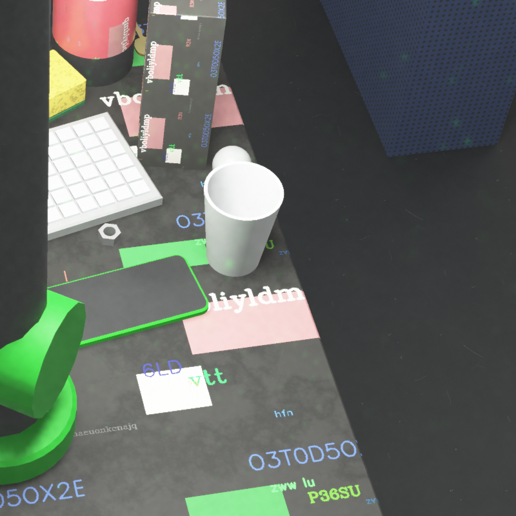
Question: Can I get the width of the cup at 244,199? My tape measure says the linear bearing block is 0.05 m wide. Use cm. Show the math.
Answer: Distance ≈ 142.1 cm
Edges: (205, 220), (275, 217)
Size in the image = sqrt((275 - 205)^2 + (220 - 217)^2) = 70 px
Focal length ≈ 1550 px
Real size = distance * size in the image / focal length = 142.1 * 70 / 1550 = 6.4 cm
